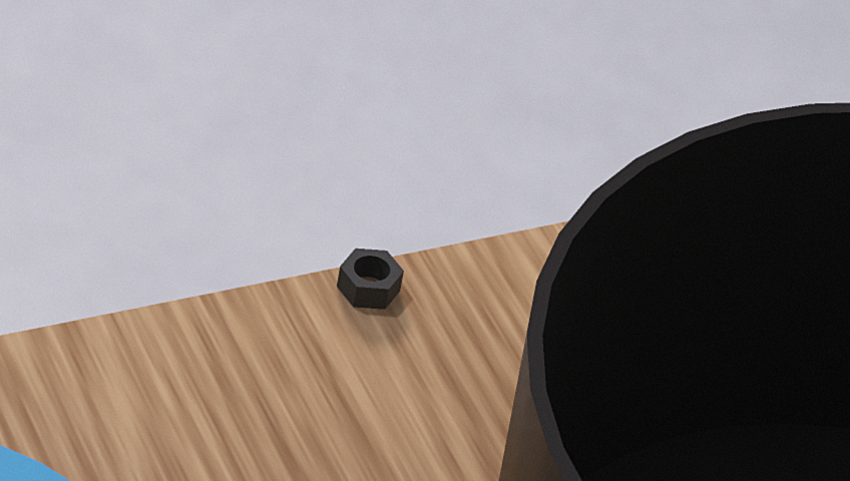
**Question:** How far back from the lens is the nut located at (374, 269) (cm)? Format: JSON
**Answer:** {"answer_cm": 75.3}

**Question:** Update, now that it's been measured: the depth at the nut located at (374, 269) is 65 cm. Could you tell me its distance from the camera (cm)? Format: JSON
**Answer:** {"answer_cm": 65}

